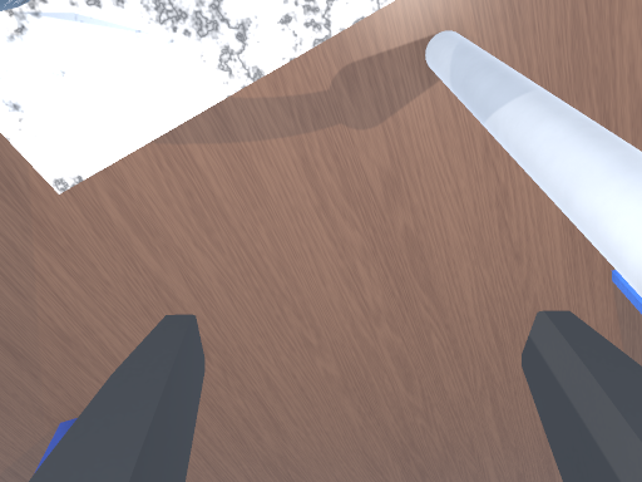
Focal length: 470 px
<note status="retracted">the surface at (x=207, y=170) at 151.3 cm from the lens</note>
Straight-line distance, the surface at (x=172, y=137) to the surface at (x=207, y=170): 11.4 cm.
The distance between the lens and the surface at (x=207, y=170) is 119.2 cm.
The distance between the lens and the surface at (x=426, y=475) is 194.1 cm.
